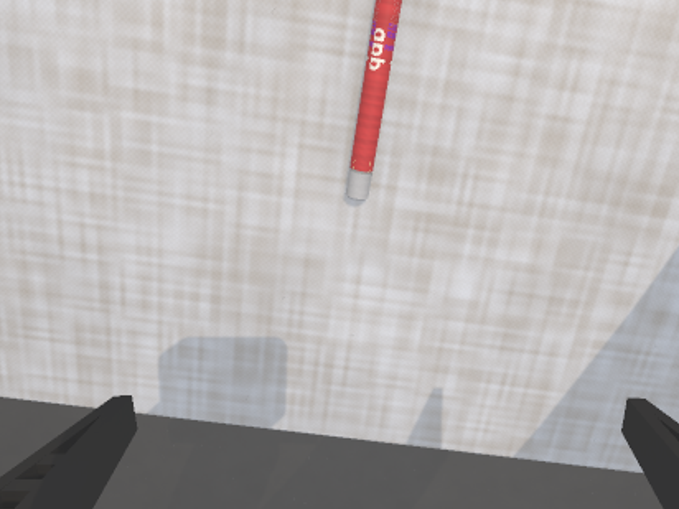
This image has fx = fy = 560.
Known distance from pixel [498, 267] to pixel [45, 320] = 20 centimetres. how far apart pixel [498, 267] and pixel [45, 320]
Straight line: 20 centimetres.
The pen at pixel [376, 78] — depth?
Depth: 20.4 centimetres.
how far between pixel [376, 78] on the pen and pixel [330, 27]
I get 2.6 centimetres.
